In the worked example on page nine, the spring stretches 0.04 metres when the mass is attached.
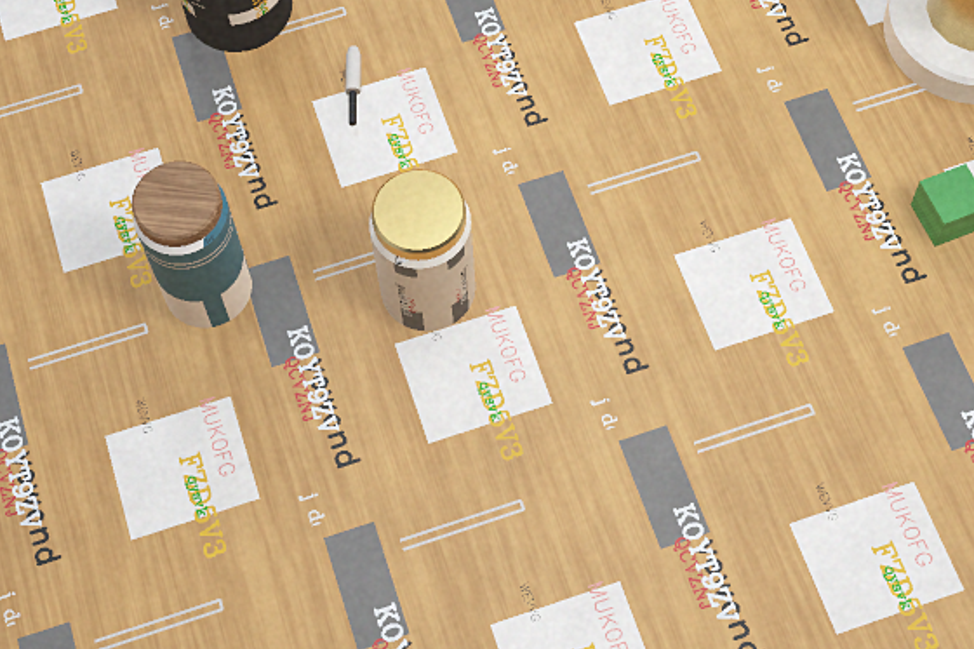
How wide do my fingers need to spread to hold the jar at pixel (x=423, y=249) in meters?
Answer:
It measures about 0.07 metres.
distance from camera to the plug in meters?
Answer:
Somewhere near 1.48 metres.
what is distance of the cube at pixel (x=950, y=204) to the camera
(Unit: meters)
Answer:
Its depth is about 1.38 metres.
